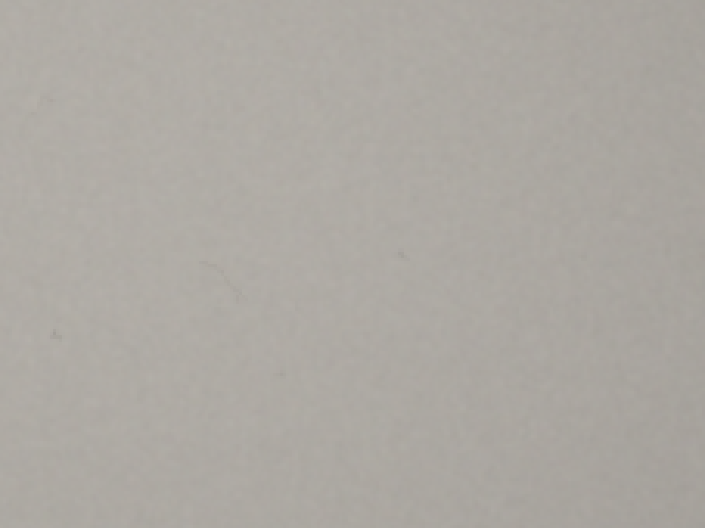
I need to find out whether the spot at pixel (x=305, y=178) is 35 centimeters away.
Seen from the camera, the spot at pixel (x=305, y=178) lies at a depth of 25.7 centimeters.
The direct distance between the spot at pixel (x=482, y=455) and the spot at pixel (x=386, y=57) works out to 9.7 centimeters.
